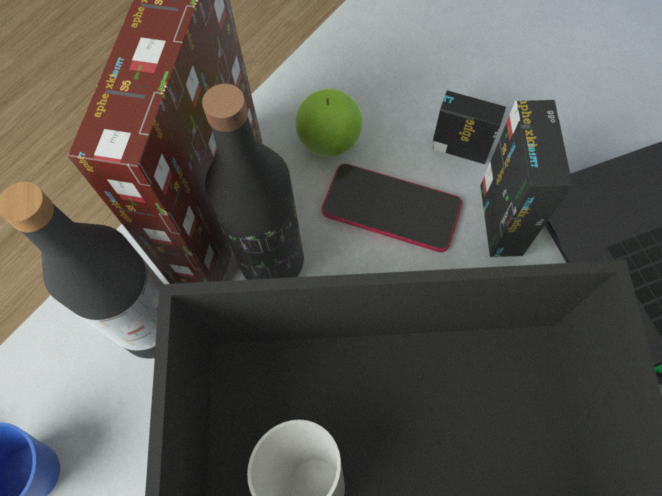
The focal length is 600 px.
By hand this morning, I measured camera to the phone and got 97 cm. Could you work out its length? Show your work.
Depth ≈ 97.0 cm (as stated)
Edge pixels: (329, 188), (455, 226)
Size in pixels = √((455 - 329)² + (226 - 188)²) = 132 px
Physical size = depth · size in pixels / focal length = 97.0 · 132 / 600 = 21.3 cm
